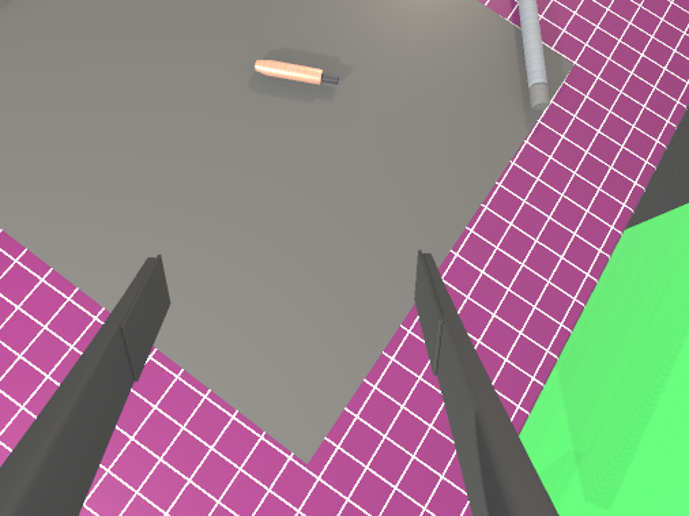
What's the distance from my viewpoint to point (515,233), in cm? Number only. 31.6
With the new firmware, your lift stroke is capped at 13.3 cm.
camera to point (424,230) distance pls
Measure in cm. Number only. 30.9
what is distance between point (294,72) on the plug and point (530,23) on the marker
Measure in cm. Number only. 15.9
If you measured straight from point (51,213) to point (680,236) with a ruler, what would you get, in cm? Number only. 92.3
